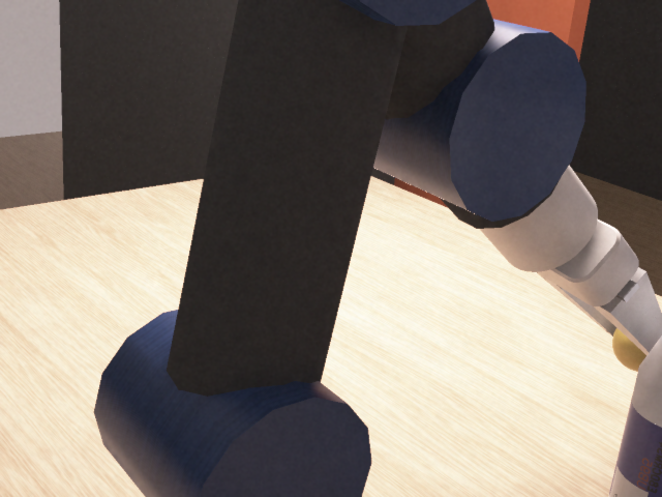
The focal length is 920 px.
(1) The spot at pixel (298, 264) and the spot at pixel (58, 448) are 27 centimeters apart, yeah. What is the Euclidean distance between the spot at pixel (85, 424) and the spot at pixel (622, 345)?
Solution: 31 centimeters.
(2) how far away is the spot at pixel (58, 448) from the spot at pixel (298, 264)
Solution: 27 centimeters.
